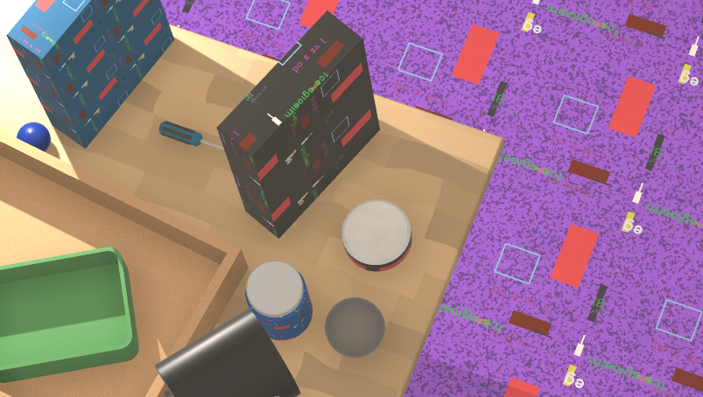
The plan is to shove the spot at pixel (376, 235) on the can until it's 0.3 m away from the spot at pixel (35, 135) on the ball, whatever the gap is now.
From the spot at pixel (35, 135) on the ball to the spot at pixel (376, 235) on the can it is 0.4 m.
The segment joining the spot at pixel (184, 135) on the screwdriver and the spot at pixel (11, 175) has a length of 0.2 m.
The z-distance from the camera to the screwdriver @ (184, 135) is 3.4 m.
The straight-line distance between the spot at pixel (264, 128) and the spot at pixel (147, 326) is 0.4 m.
